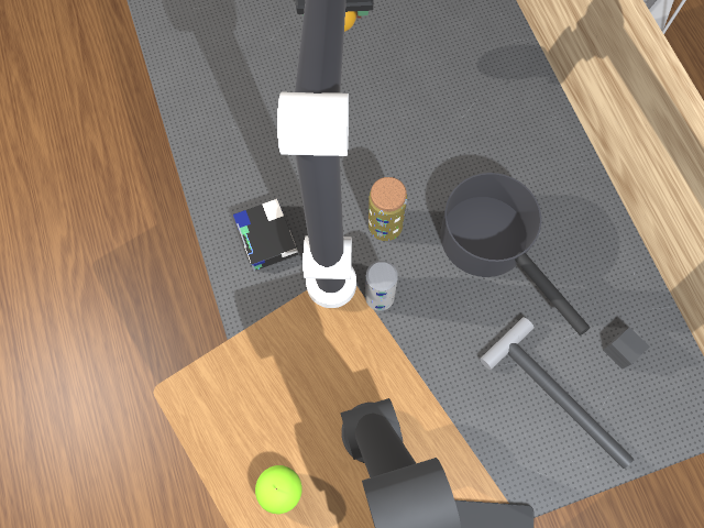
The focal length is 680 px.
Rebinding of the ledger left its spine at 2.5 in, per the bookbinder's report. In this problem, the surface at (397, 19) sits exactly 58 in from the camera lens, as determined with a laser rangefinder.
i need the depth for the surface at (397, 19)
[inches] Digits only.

58

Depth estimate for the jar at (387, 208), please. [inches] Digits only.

45.8

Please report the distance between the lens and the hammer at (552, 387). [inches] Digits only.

46.7

